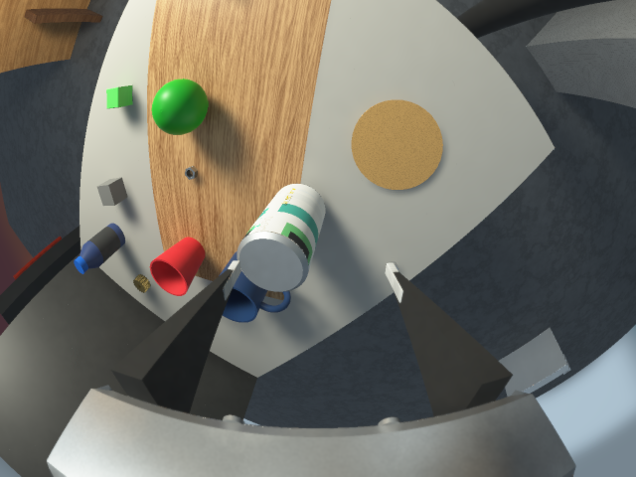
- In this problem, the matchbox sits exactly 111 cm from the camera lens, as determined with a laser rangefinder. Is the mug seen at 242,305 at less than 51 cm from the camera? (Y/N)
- Y
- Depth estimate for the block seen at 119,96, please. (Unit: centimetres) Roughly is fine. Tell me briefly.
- The distance from the camera to the block seen at 119,96 is 24 cm.
